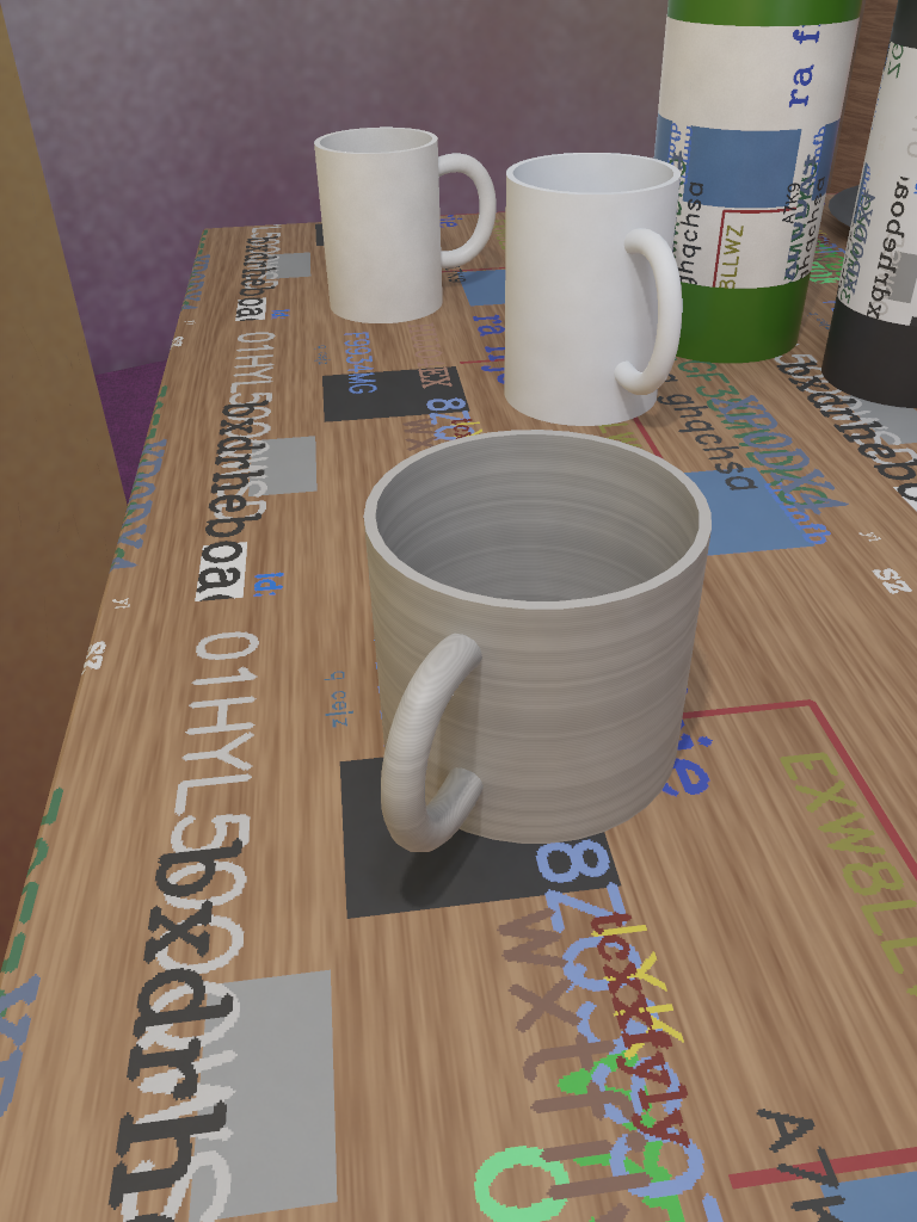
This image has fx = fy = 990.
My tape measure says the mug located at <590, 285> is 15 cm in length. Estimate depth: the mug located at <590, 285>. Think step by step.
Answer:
Real size ≈ 15.0 cm (given)
Edges: (593, 153), (593, 425)
Size in the image = 425 − 153 = 272 px
Depth = focal length × real size ÷ size in the image = 990 × 15.0 ÷ 272 = 54.6 cm
